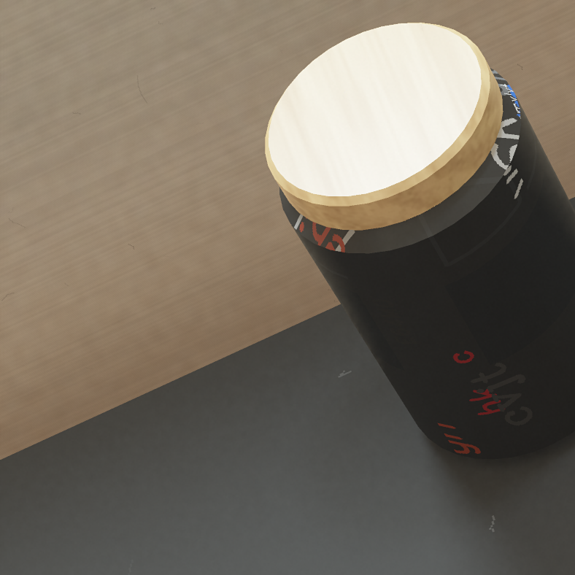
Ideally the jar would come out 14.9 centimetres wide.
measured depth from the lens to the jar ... 82 centimetres
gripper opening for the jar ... 7.6 centimetres
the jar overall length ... 14.4 centimetres
